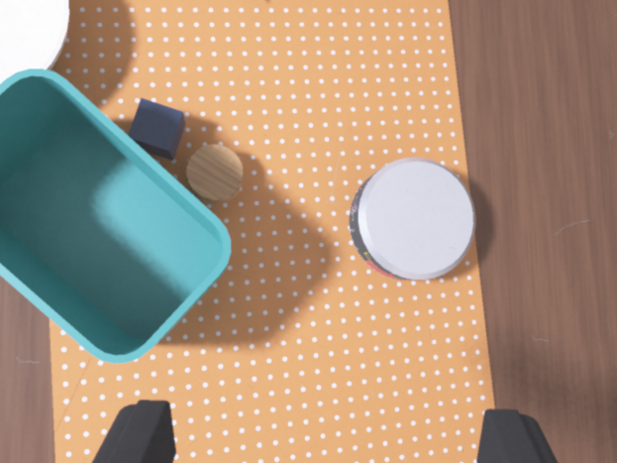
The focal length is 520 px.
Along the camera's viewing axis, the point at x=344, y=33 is 39.9cm out.
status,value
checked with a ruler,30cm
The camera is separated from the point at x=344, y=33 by 30cm.
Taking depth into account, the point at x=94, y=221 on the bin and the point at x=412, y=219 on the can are 16.1cm apart.
